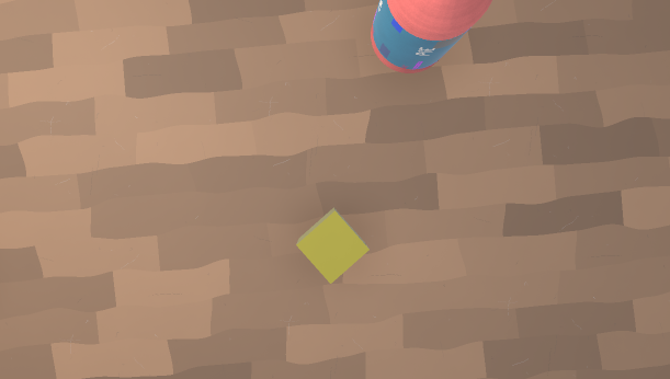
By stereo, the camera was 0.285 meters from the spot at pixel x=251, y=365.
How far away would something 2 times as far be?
0.57 meters
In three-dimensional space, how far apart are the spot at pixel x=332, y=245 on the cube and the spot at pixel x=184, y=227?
0.095 meters
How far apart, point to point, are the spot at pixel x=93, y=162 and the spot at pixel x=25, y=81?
0.065 meters
